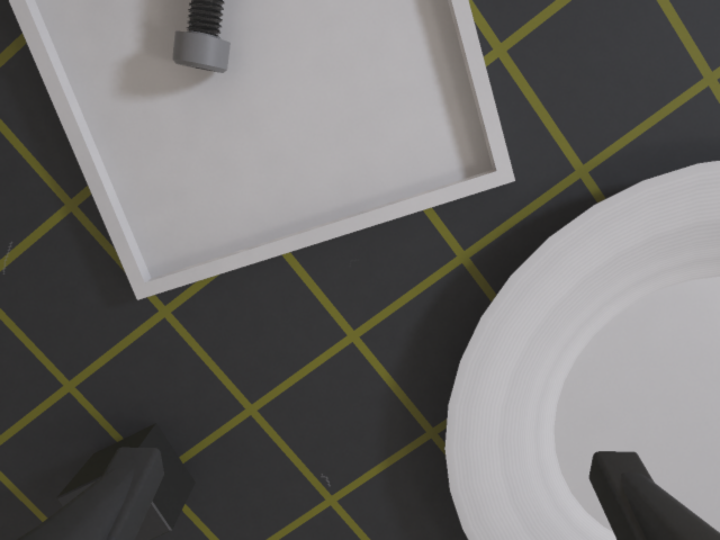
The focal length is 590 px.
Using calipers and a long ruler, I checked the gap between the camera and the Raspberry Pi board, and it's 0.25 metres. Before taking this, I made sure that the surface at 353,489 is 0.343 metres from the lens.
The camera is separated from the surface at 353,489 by 0.343 metres.
